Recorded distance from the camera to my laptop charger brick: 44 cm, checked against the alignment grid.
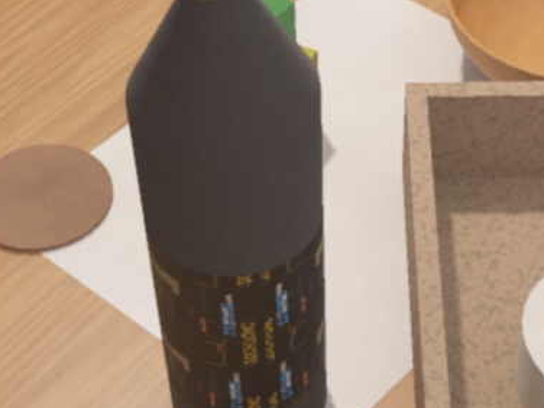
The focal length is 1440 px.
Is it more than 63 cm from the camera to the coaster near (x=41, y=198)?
Yep
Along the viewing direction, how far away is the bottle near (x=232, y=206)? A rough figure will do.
64 cm
